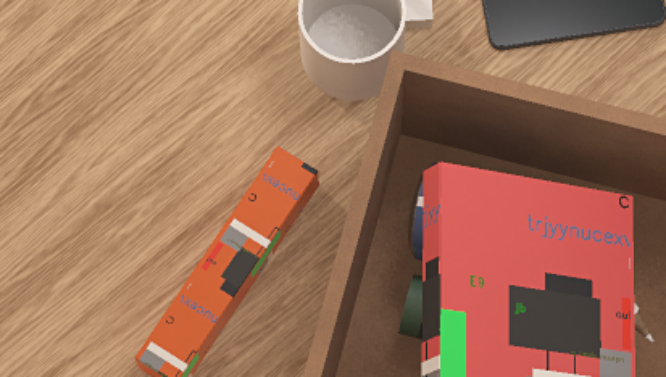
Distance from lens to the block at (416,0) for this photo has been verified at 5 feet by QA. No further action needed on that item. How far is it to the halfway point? 2.5 feet.
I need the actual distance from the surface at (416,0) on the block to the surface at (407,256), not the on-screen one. 0.5 feet.
